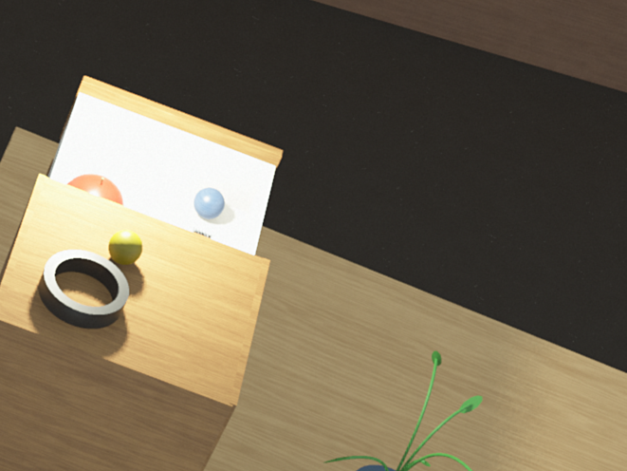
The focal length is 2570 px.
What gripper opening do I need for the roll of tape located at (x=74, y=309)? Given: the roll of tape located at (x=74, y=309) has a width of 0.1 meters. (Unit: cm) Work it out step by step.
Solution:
Actual span = 10.0 cm (as stated)
Answer: 10.0 cm
